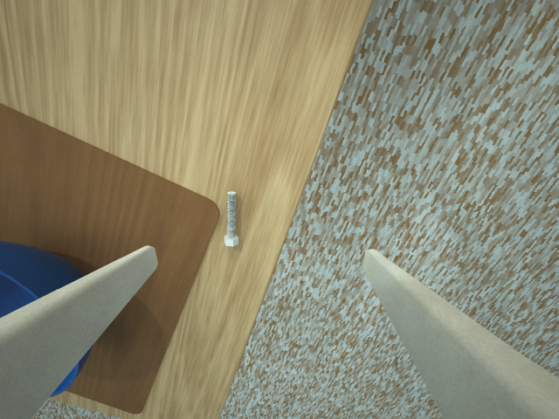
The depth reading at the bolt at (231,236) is 199 millimetres.
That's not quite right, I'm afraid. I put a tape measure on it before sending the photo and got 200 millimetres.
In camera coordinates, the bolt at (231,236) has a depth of 200 millimetres.
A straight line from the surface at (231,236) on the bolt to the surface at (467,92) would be 1159 millimetres long.
